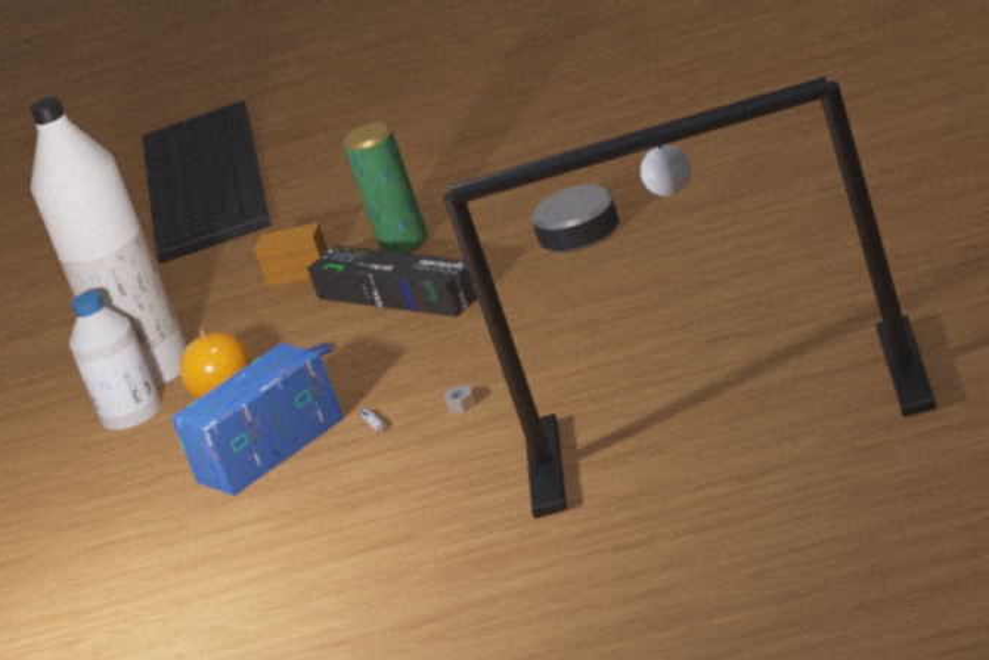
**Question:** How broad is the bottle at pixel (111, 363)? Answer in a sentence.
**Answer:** In reality, the bottle at pixel (111, 363) is 0.2 ft wide.

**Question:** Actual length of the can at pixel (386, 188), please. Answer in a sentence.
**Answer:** The true length of the can at pixel (386, 188), not its pixel size, is 0.5 ft.

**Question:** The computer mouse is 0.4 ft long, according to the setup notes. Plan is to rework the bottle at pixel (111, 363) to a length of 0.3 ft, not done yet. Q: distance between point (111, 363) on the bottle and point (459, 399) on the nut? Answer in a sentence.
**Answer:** In the real scene, point (111, 363) on the bottle and point (459, 399) on the nut are separated by 1.2 ft, point to point.

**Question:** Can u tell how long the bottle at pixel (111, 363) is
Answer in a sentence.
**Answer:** The span of the bottle at pixel (111, 363) along its longest direction is 0.5 ft.

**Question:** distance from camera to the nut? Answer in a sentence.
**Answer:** The z-distance from the camera to the nut is 9.9 ft.

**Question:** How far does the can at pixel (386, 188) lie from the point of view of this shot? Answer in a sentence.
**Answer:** The z-distance from the camera to the can at pixel (386, 188) is 10.9 ft.

